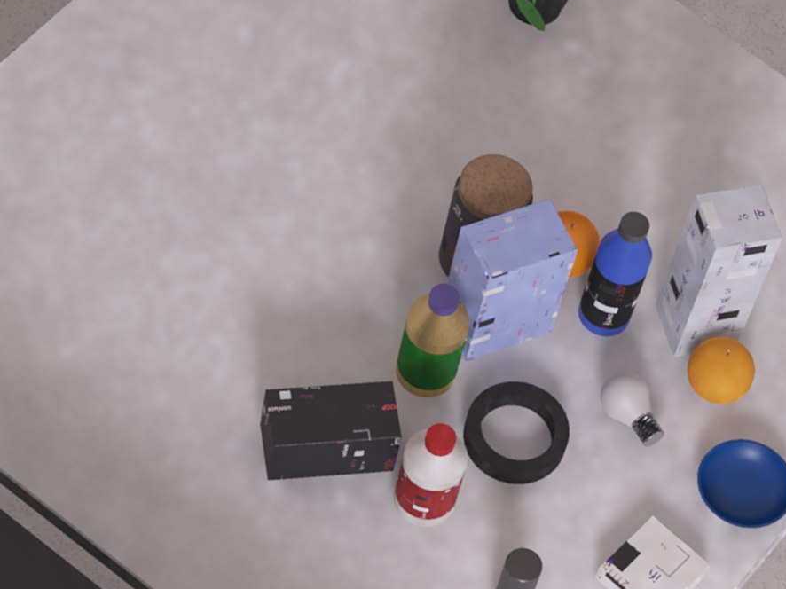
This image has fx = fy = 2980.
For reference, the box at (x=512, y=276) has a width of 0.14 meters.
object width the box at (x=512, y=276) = 0.14 meters
